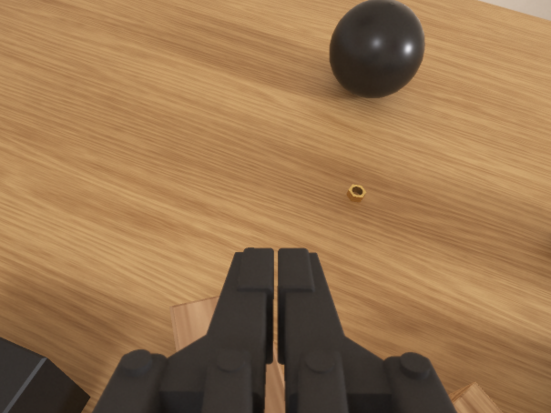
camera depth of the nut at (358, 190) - 23.9 cm
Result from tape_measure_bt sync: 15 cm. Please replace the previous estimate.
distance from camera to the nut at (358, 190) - 15 cm
